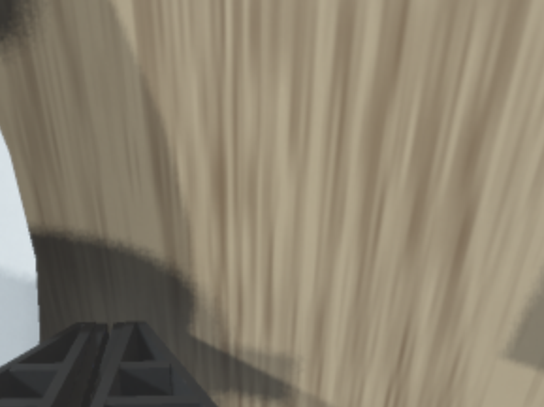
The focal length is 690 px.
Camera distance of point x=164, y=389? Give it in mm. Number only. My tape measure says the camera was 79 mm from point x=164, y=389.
79
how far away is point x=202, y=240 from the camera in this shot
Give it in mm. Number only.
85
